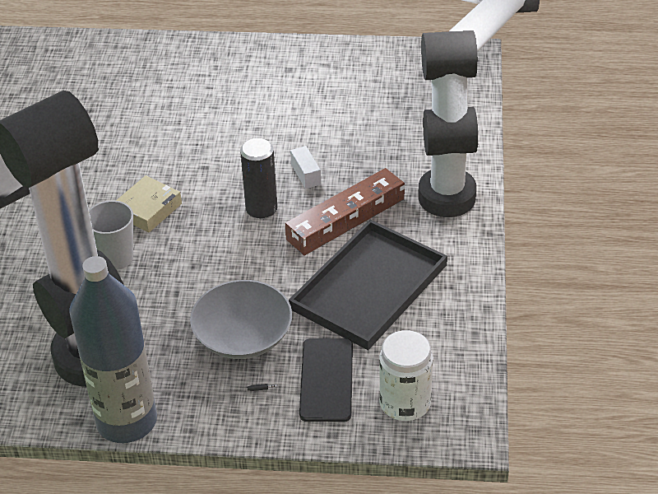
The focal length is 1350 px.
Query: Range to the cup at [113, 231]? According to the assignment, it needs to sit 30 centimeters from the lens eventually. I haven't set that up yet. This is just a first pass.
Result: The camera is separated from the cup at [113, 231] by 208 centimeters.
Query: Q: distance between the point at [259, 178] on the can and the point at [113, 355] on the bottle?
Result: Measured point to point, the point at [259, 178] on the can and the point at [113, 355] on the bottle are 49 centimeters apart.
